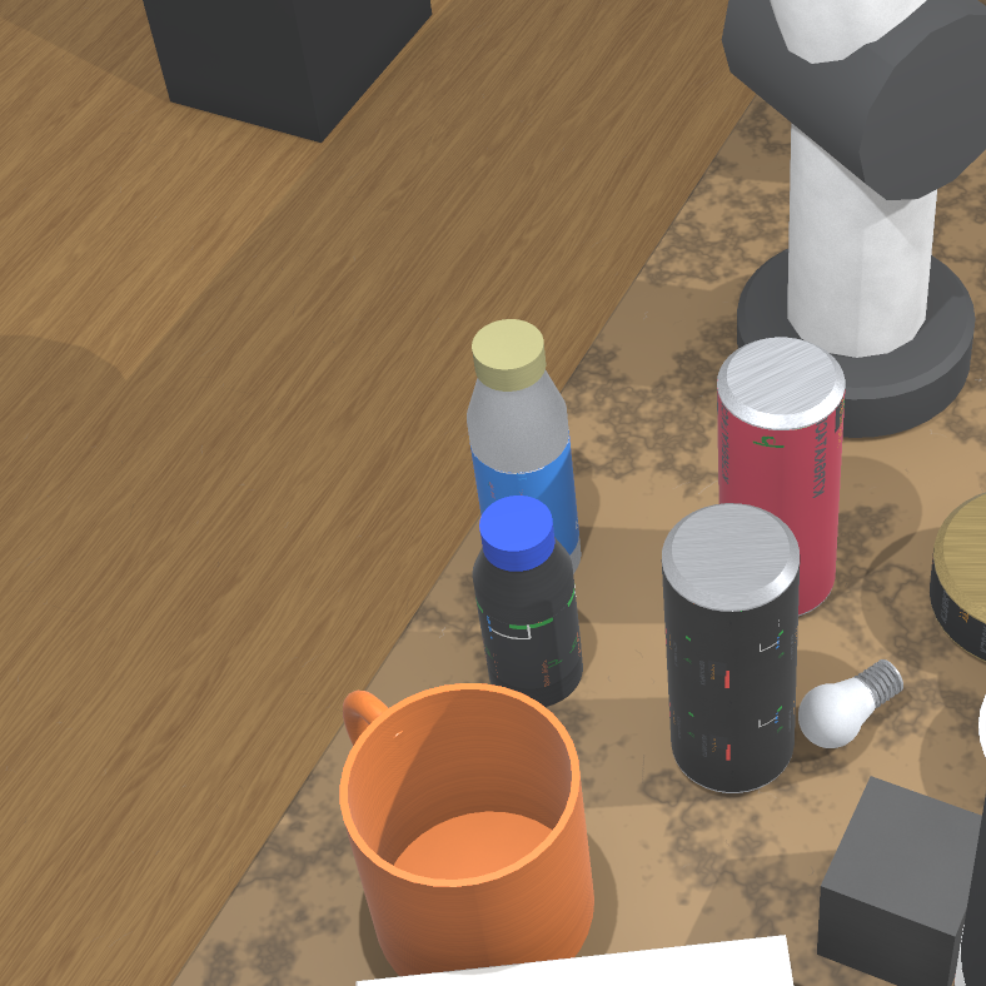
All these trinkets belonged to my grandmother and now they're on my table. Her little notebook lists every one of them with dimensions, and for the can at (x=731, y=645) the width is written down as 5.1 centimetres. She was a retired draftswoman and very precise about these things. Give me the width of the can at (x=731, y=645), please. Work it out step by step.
Real size ≈ 5.1 cm (given)
Answer: 5.1 cm
